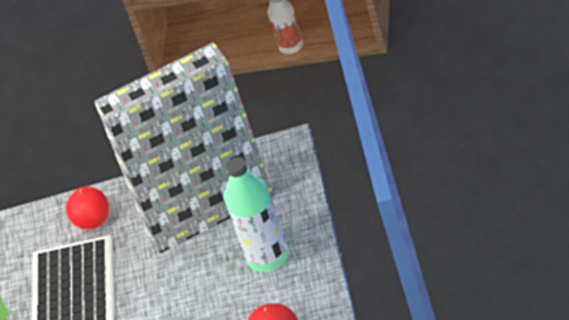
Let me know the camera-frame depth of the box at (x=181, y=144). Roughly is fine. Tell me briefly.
The box at (x=181, y=144) sits 3.9 meters from the camera.
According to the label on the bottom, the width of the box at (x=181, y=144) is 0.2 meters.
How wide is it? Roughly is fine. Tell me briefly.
Measured across, the box at (x=181, y=144) comes to 0.2 meters.
